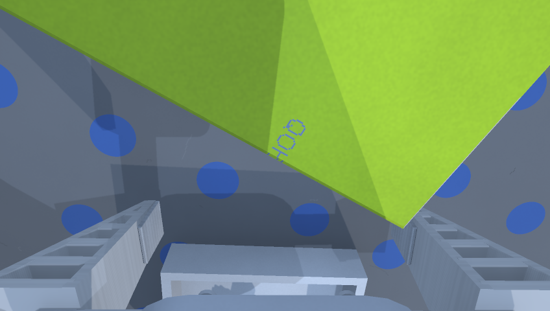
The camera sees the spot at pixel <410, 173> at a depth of 6.5 centimeters.
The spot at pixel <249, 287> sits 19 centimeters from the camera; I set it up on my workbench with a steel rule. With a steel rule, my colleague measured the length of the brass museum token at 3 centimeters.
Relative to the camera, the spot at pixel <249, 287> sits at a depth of 19 centimeters.
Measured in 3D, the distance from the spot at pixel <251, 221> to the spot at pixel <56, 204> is 9.7 centimeters.
